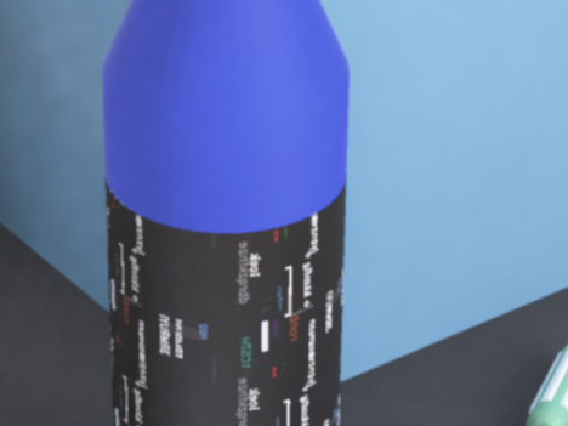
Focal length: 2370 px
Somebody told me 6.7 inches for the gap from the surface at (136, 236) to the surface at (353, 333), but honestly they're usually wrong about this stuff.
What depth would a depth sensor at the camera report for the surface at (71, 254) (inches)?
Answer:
I'd estimate 37.8 inches.
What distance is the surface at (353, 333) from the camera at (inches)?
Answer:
Depth: 35.5 inches.
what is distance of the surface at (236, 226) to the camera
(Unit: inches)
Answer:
Estimated at 28.1 inches.
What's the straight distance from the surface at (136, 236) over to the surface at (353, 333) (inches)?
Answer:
That's roughly 7.6 inches.
